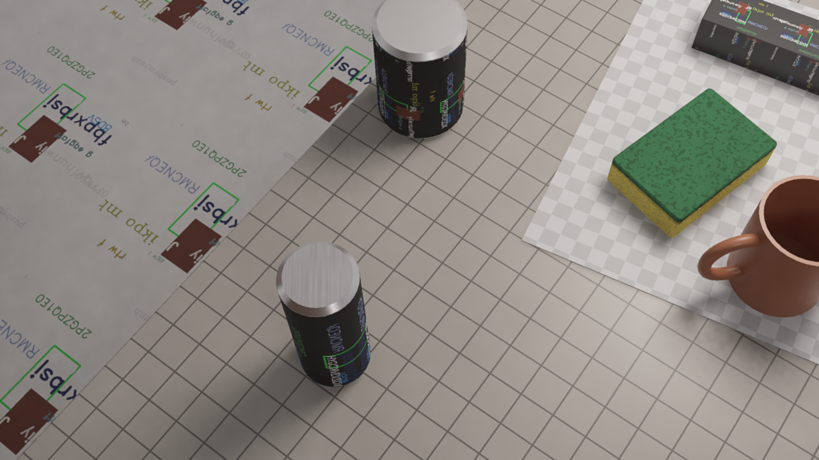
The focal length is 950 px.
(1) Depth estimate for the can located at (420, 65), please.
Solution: 72cm
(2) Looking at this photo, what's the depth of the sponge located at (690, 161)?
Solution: 75.4cm
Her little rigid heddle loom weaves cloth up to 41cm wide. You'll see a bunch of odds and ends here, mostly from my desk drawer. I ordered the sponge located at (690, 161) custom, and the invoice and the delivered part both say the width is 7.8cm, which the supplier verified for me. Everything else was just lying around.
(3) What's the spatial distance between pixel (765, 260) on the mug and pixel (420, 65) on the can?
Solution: 28.8cm
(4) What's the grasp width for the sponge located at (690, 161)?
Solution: 7.8cm
